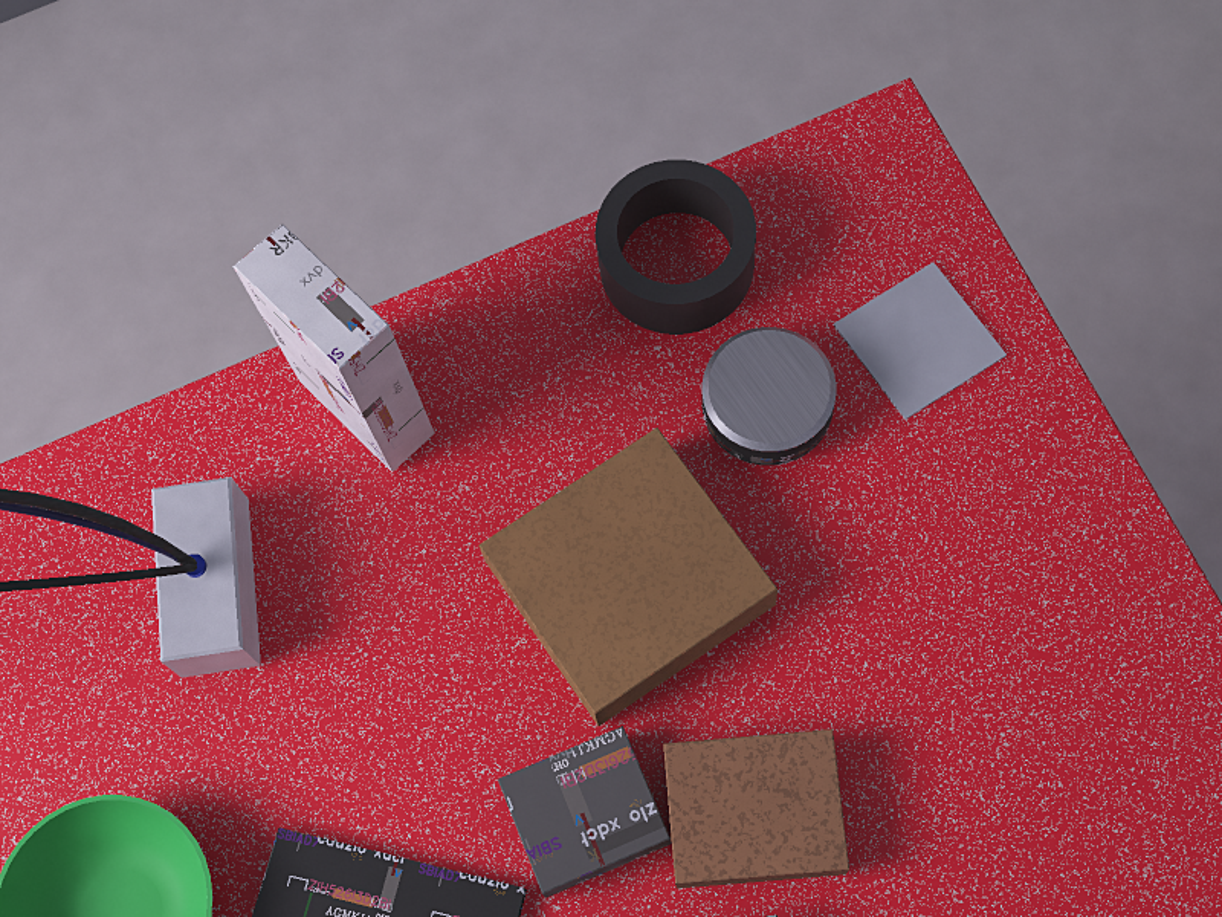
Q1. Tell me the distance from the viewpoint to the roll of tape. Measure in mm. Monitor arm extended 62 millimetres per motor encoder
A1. approximately 1169mm

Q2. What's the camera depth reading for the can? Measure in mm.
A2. approximately 1104mm

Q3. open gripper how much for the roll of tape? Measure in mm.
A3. approximately 102mm

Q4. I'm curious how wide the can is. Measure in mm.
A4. approximately 83mm

